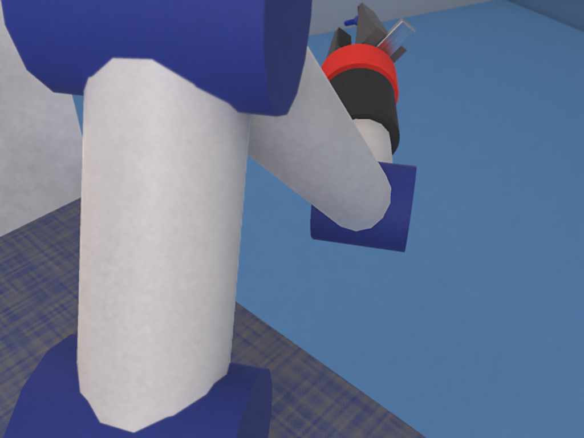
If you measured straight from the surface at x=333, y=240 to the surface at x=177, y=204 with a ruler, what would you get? 11.2in
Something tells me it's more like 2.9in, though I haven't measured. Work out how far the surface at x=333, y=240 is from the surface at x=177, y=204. 11.2in
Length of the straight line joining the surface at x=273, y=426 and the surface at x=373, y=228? 6in
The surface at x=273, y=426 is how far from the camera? 16.1in
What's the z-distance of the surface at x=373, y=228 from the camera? 16.2in
